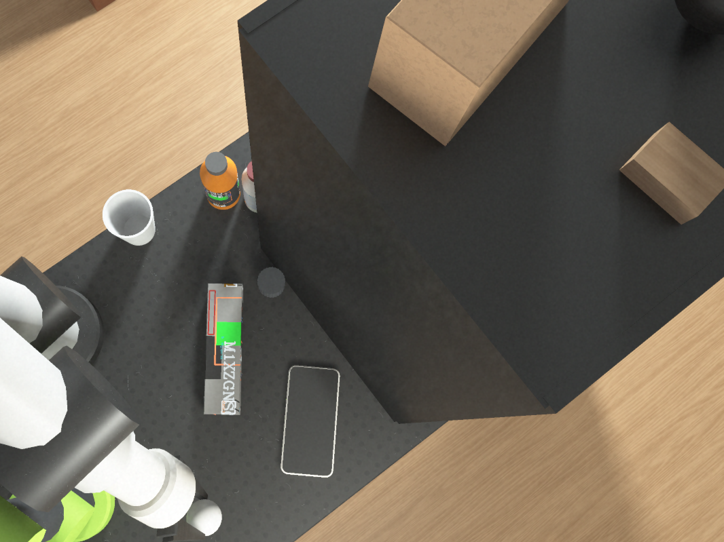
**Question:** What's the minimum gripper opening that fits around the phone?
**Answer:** 7.4 cm.

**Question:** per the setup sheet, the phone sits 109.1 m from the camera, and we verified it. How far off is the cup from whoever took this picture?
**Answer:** 115.3 cm.

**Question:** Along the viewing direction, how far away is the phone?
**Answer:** 109.1 m can't be right. It looks like about 109.1 cm.

